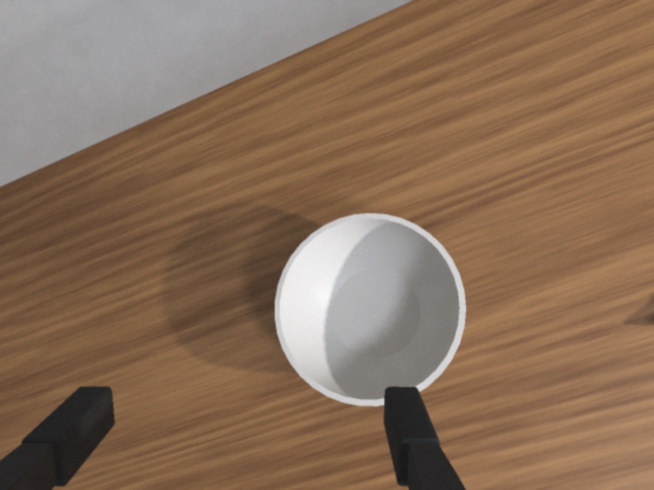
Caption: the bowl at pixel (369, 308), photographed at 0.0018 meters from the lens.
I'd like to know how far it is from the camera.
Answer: That 0.0018 meters doesn't fit this picture. I'd estimate 0.269 meters.
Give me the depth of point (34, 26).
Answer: 1.468 meters
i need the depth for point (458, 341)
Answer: 0.219 meters
